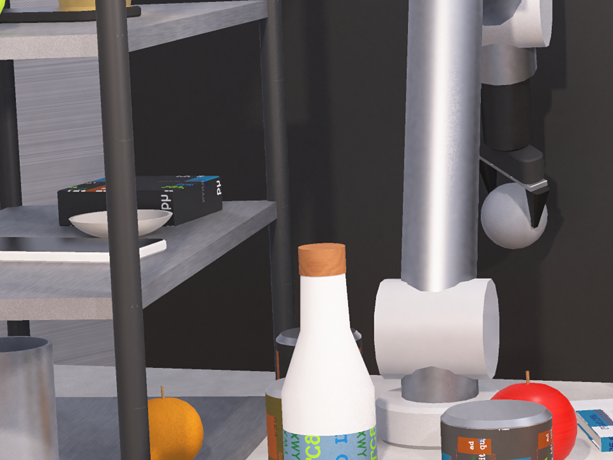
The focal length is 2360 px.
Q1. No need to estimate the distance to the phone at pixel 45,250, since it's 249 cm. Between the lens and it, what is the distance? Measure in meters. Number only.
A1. 2.49

